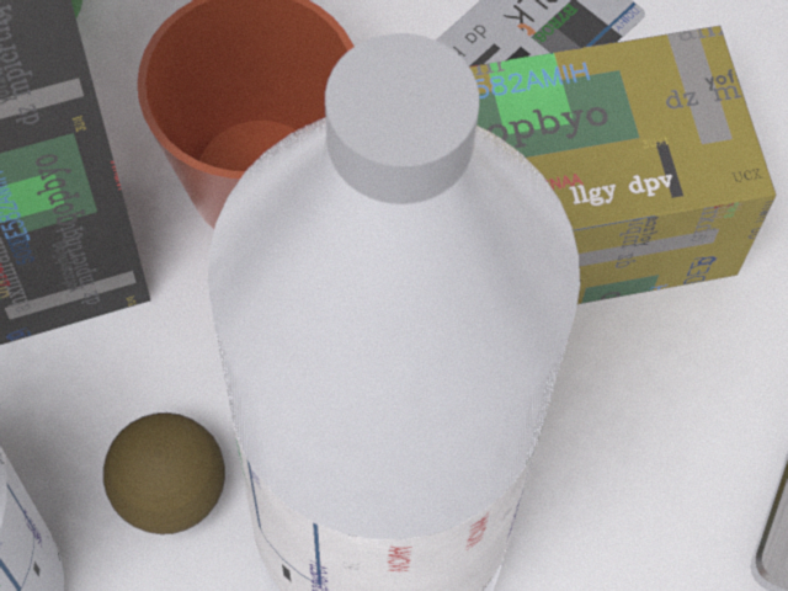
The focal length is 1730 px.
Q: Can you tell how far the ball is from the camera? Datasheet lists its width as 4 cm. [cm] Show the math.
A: Actual span ≈ 4.0 cm, as given
Edge pixels: (102, 473), (224, 473)
Apparent span = 224 − 102 = 122 px
Depth = focal length × actual span ÷ apparent span = 1730 × 4.0 ÷ 122 = 56.7 cm
